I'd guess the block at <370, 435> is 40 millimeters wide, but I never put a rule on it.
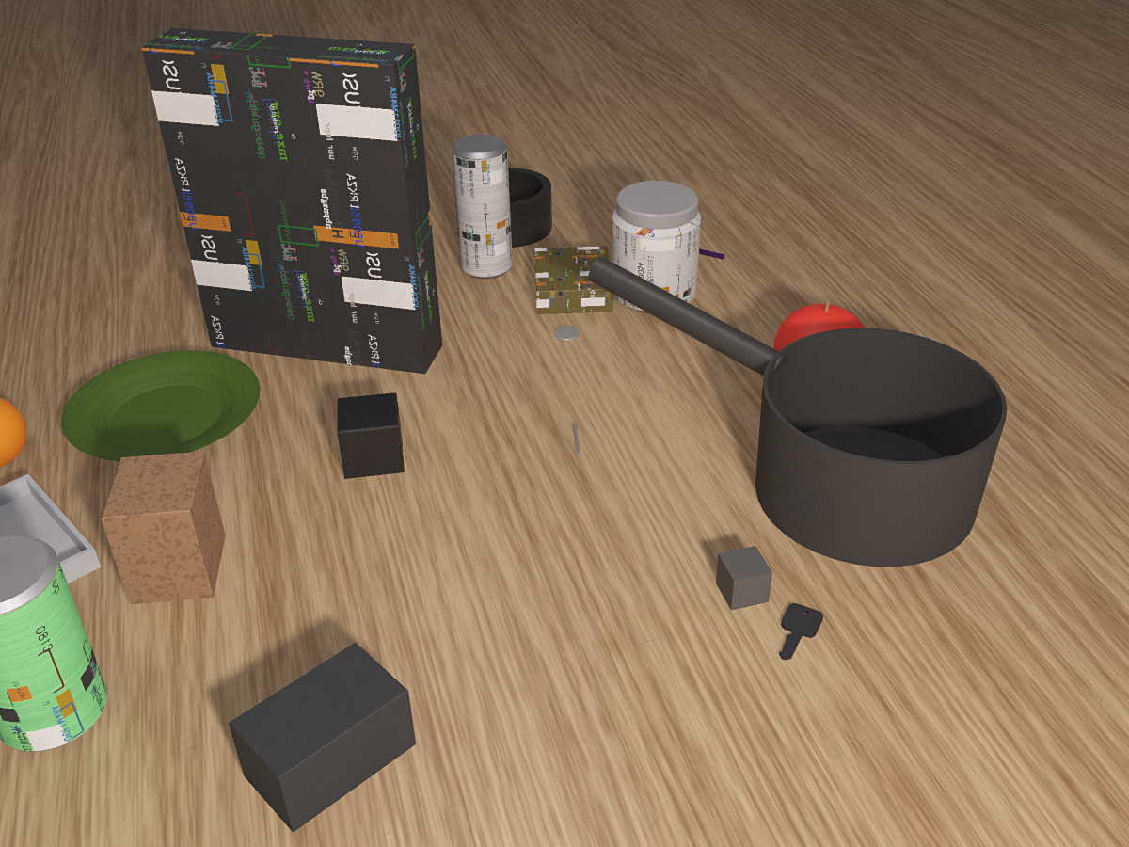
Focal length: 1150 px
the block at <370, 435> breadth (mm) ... 48
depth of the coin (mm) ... 1068
